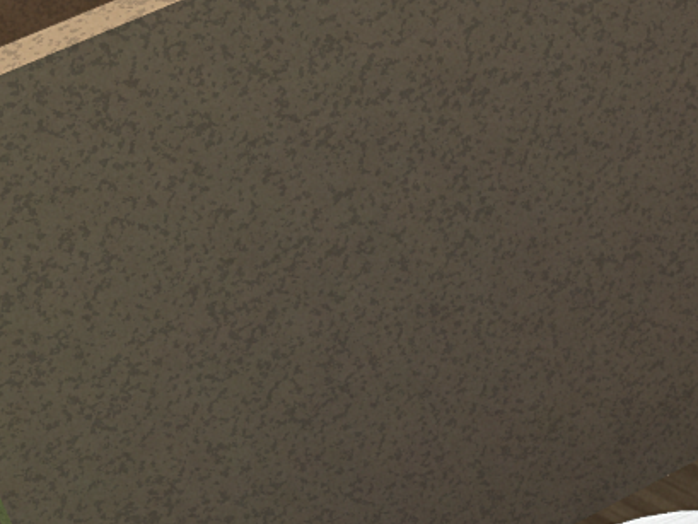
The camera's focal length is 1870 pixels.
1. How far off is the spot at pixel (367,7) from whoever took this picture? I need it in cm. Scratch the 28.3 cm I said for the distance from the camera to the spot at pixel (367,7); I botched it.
35.4
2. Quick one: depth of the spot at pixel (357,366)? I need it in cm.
39.6
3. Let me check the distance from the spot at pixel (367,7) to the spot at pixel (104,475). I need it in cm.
10.9
